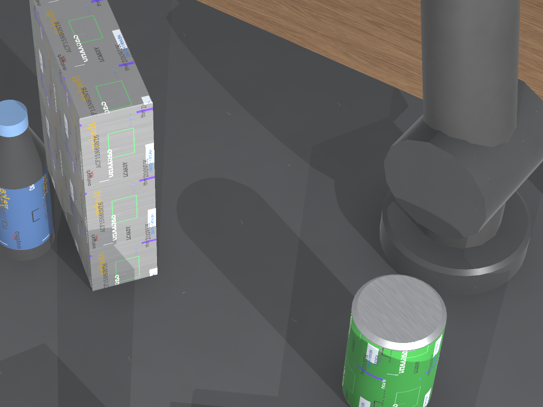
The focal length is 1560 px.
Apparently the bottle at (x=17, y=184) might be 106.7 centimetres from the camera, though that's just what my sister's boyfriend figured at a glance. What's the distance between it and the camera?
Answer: 129.1 centimetres
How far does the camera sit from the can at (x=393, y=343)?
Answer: 118.8 centimetres
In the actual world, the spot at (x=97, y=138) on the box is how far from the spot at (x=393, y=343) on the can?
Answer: 27.8 centimetres
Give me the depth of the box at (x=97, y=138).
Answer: 120.7 centimetres
